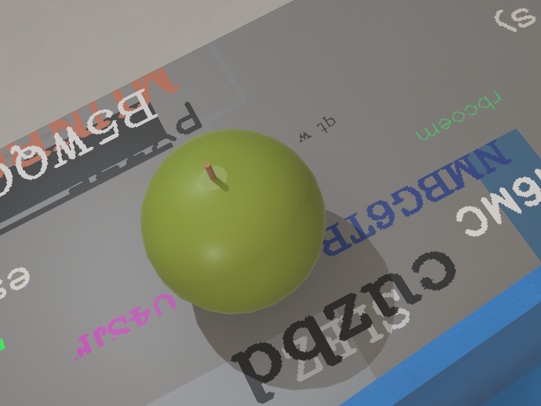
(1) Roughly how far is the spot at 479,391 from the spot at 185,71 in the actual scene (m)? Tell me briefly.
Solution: About 0.234 m.
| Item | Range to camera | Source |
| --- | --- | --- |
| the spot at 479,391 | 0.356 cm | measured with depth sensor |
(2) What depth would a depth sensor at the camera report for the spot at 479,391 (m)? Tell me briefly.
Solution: I think there's been a mix-up: it looks like 0.356 m, not 0.356 cm.
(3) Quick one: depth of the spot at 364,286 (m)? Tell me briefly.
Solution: Its depth is about 0.412 m.
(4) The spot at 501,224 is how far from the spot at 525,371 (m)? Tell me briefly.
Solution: Roughly 0.072 m in a straight line.
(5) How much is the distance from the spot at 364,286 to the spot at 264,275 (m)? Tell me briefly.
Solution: Roughly 0.063 m in a straight line.
